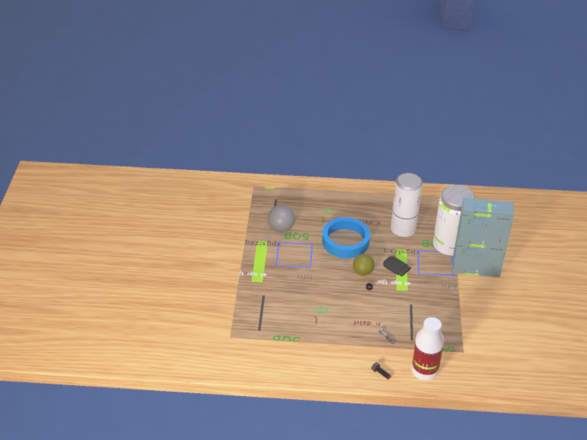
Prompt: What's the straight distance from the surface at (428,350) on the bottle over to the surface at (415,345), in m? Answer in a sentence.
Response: It comes to 0.03 metres.

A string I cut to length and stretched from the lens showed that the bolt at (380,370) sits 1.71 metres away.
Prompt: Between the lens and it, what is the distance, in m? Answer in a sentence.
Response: It's 1.71 metres away.

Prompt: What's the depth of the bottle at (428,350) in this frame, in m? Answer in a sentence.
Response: The depth is 1.66 metres.

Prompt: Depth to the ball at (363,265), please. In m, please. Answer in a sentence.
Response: It's 1.87 metres away.

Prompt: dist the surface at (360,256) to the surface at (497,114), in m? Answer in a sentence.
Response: I get 2.1 metres.

